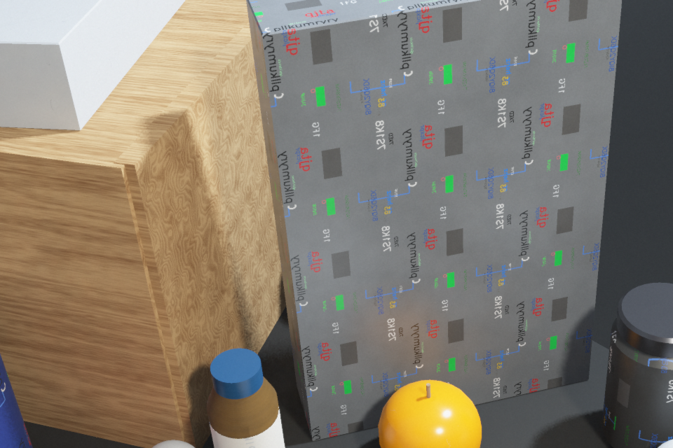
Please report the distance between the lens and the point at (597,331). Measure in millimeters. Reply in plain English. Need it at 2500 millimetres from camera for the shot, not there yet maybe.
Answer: The camera is 1877 millimetres from the point at (597,331).
